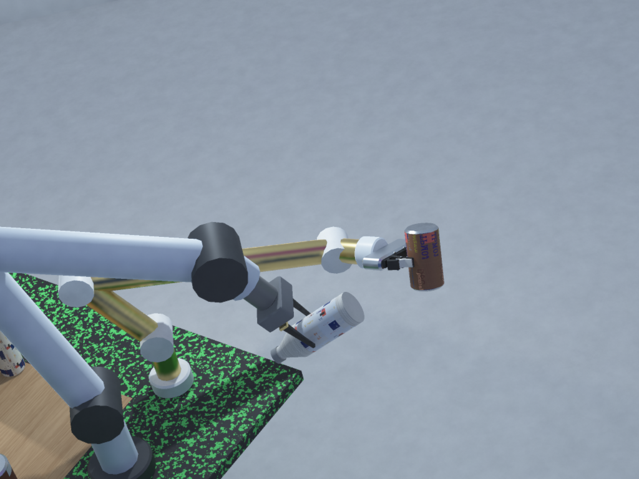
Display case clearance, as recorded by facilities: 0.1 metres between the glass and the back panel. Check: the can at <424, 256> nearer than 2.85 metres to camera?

Yes

